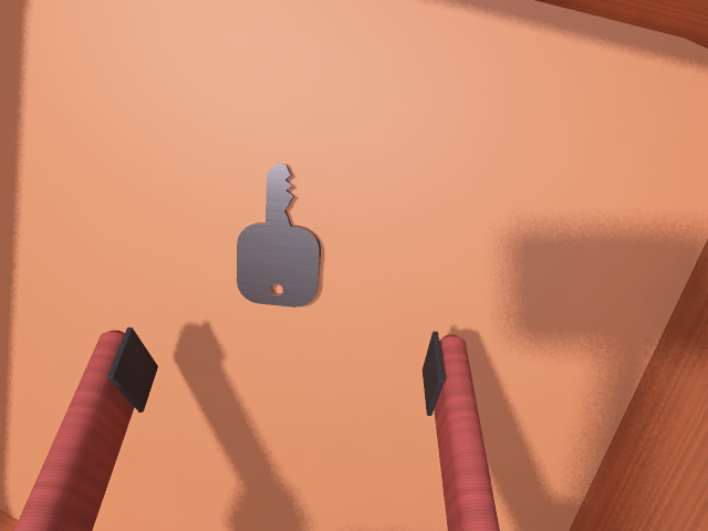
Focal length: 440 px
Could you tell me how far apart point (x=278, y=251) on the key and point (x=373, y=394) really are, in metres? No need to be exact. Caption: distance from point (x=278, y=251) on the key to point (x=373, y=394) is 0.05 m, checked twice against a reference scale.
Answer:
0.05 m
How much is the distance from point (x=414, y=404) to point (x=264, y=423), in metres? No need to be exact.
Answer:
0.05 m
